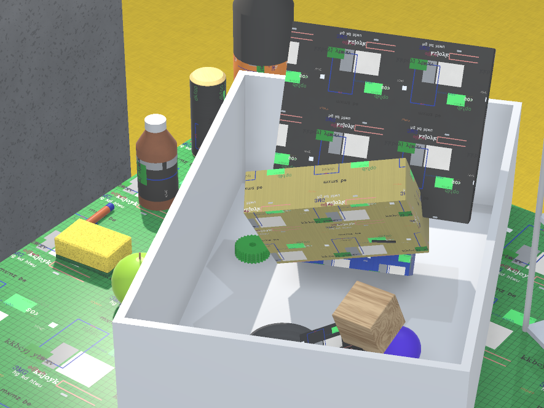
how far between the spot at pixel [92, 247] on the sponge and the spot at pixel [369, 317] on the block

0.46 meters

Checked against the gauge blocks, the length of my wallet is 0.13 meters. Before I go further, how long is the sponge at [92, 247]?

0.09 meters

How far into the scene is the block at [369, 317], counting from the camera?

1.88 meters

